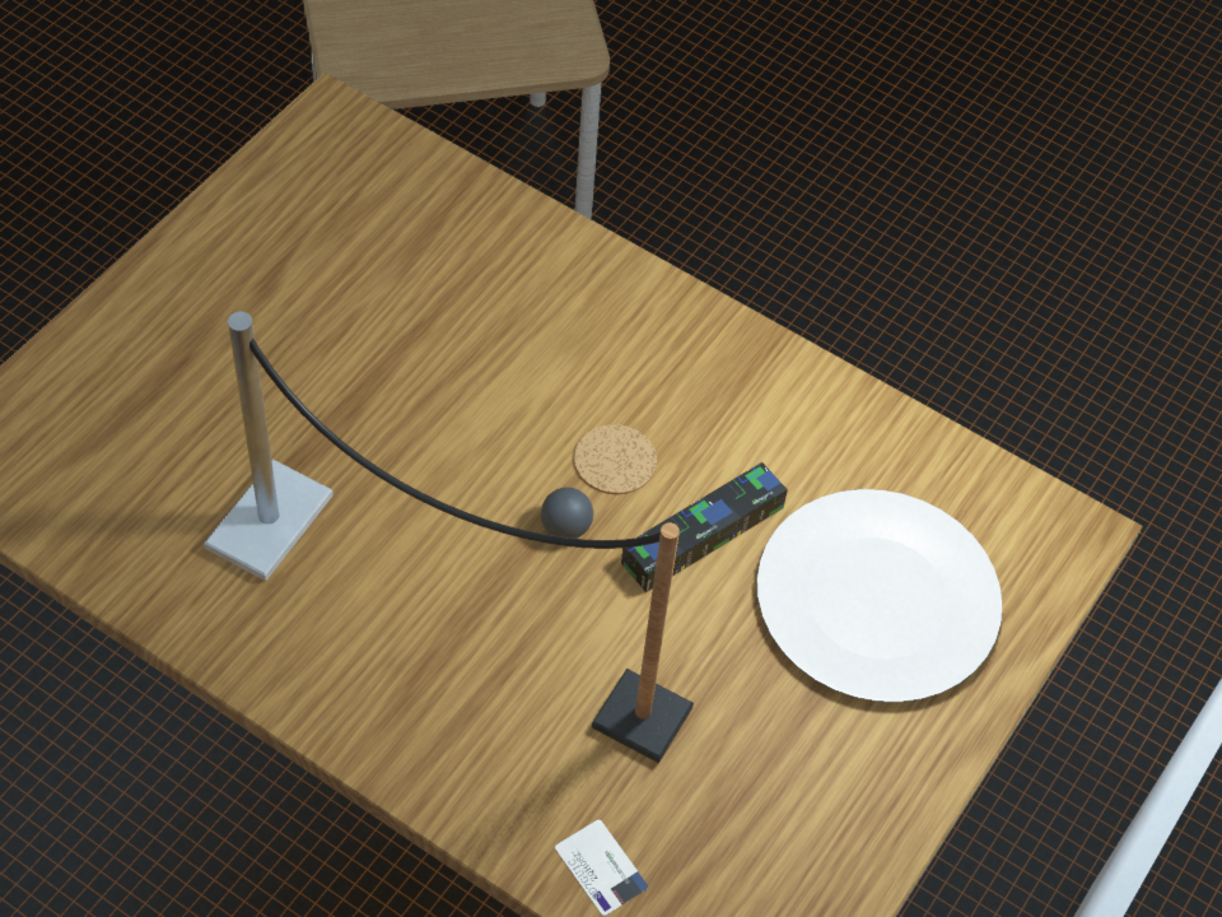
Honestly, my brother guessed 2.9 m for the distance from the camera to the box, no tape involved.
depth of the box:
2.2 m.
